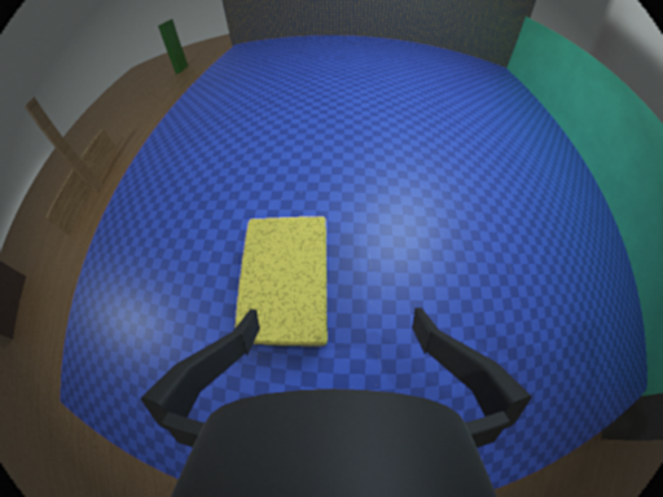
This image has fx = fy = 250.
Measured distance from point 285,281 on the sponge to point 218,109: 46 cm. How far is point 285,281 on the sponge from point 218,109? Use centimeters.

46 cm

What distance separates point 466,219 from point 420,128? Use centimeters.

20.7 cm

